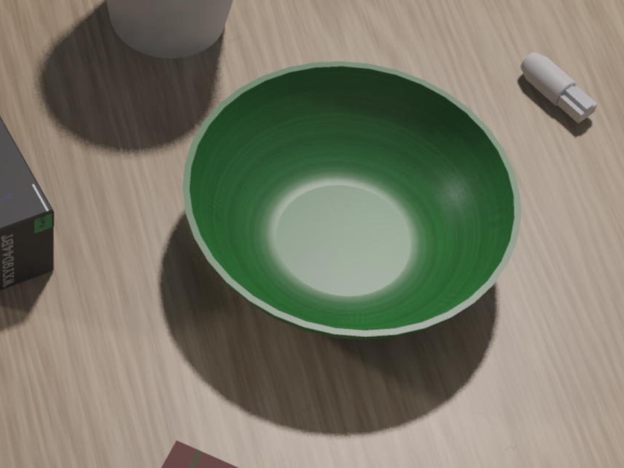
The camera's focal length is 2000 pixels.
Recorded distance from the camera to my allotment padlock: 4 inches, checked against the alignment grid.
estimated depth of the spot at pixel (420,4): 40 inches
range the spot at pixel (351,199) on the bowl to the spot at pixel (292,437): 5.1 inches
